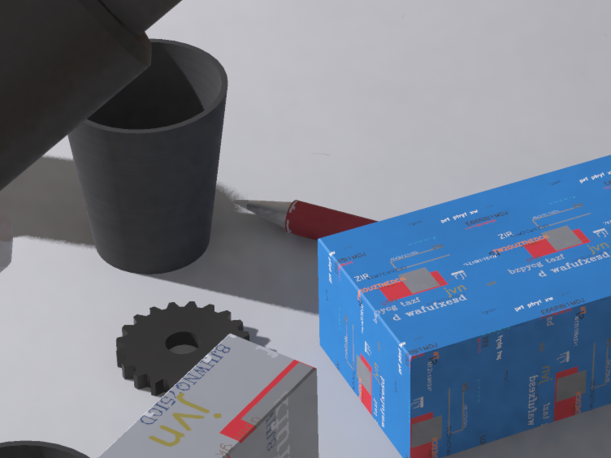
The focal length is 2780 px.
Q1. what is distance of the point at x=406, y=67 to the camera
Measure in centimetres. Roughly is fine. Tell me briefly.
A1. Around 146 centimetres.

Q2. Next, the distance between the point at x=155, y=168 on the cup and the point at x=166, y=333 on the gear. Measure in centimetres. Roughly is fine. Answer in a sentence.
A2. The distance is about 8 centimetres.

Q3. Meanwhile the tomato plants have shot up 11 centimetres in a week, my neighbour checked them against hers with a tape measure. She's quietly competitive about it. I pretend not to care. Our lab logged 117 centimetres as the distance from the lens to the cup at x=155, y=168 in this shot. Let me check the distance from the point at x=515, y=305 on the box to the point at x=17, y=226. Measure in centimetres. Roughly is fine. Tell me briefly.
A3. 26 centimetres

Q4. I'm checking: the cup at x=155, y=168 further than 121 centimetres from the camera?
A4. no

